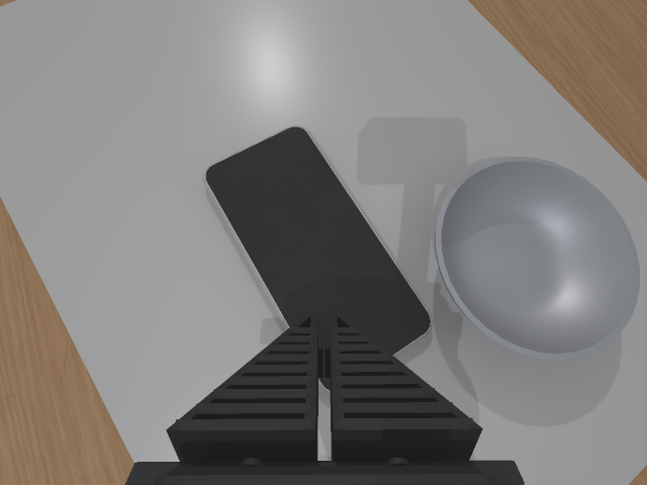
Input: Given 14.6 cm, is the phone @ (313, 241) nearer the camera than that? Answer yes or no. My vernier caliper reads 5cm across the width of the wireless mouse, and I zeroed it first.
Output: no
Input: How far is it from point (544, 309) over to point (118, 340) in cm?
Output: ~23.5 cm
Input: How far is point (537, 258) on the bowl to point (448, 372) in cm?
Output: ~8.8 cm
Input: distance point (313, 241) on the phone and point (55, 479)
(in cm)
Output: ~17 cm
